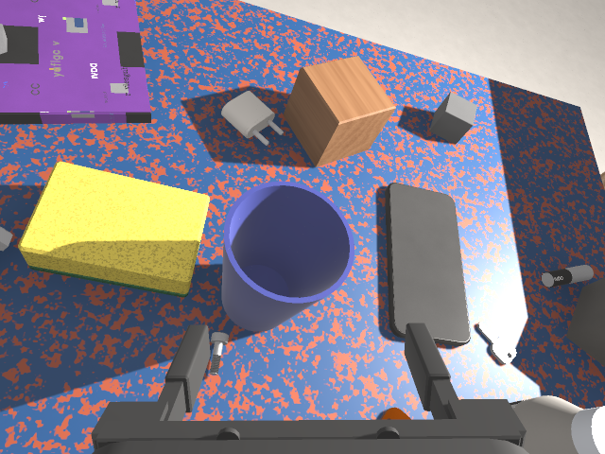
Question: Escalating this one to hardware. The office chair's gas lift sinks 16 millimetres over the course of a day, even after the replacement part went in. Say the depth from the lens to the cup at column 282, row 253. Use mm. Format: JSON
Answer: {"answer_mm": 331}

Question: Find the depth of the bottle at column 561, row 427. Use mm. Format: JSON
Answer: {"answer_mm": 243}

